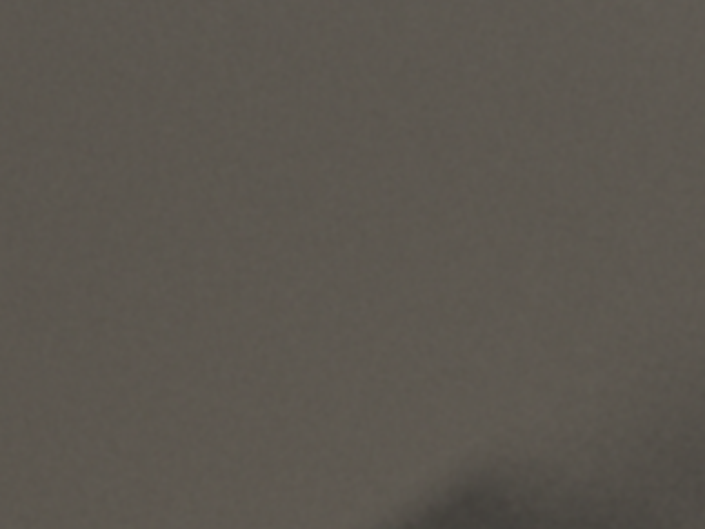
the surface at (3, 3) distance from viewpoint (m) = 0.442
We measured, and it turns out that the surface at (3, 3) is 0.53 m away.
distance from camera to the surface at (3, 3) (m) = 0.53
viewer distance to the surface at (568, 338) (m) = 0.376
